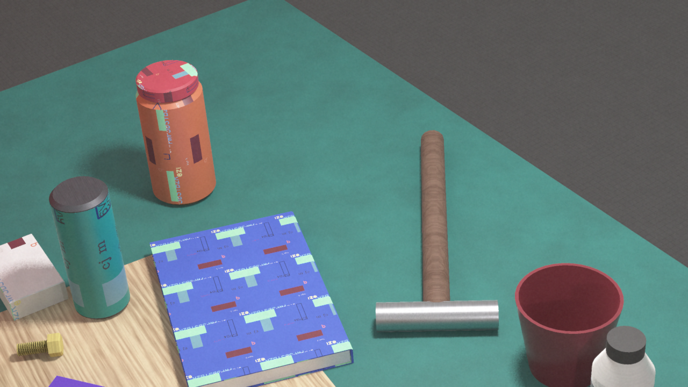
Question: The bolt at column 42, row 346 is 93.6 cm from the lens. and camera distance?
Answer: 93.6 cm

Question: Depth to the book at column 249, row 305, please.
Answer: 95.3 cm

